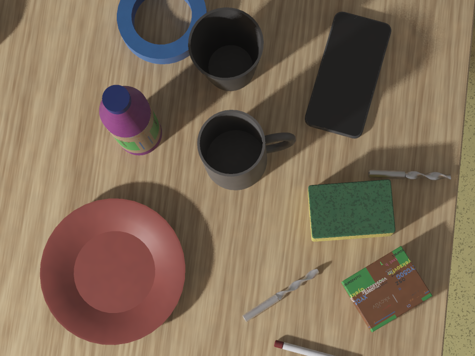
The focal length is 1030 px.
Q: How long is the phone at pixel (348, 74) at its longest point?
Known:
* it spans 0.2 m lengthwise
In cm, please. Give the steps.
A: True span = 20.0 cm, as given
Answer: 20.0 cm
